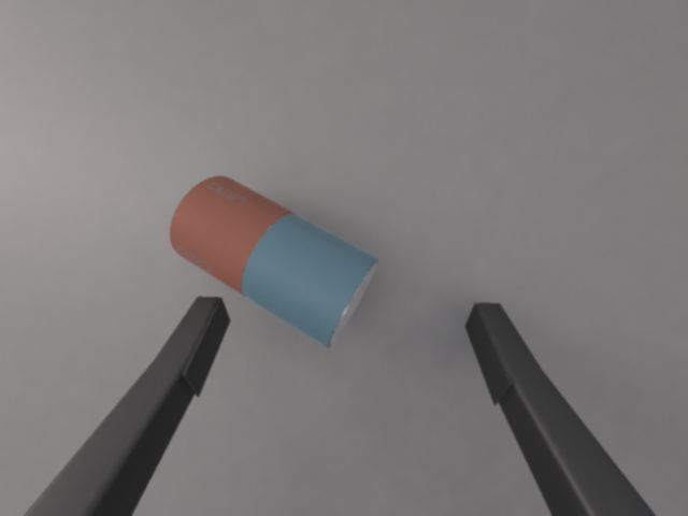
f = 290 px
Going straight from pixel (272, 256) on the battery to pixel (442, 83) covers 89 mm.
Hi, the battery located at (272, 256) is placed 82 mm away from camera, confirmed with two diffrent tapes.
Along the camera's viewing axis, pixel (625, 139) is 94 mm out.
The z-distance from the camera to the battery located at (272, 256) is 82 mm.
